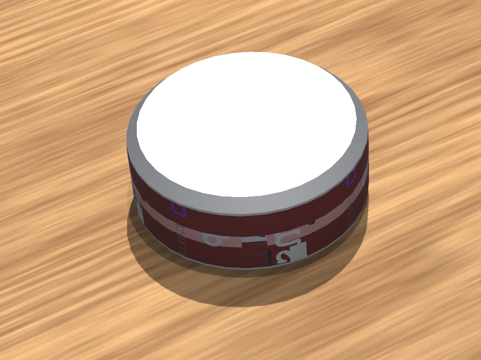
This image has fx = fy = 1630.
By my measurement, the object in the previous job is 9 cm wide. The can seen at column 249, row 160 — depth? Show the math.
Physical size: about 8.3 cm
Endpoints: (129, 162), (368, 159)
Apparent size = sqrt((368 - 129)^2 + (162 - 159)^2) = 239 px
Depth = focal length * physical size / apparent size = 1630 * 8.3 / 239 = 56.6 cm
